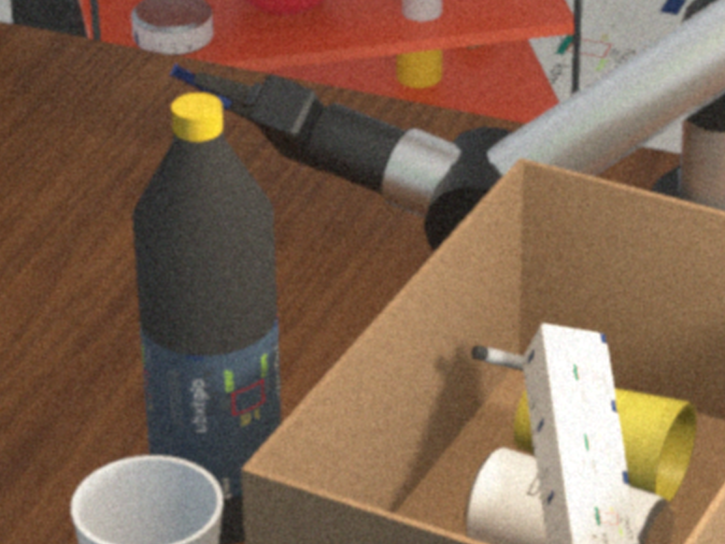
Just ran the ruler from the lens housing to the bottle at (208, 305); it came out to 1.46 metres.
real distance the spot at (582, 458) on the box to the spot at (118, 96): 0.59 metres
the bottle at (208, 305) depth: 1.46 metres
